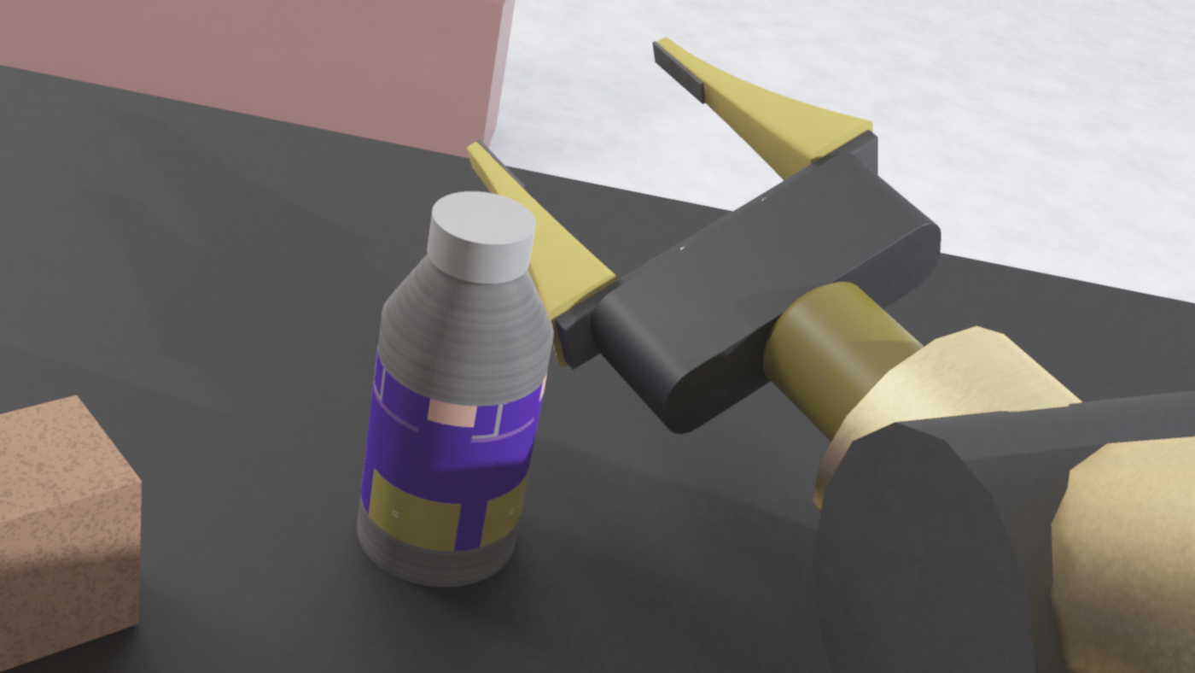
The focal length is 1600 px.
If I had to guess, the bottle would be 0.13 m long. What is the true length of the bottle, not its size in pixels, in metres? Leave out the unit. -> 0.126
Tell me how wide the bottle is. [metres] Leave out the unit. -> 0.05
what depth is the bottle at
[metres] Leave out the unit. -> 0.462
